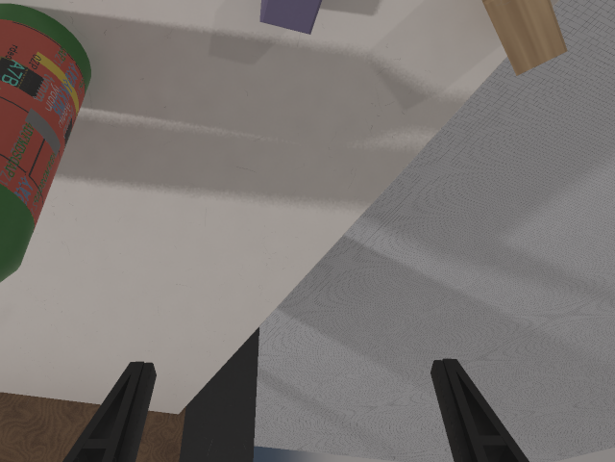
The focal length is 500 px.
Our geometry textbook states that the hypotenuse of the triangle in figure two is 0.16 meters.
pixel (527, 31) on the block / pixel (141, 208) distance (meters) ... 0.3
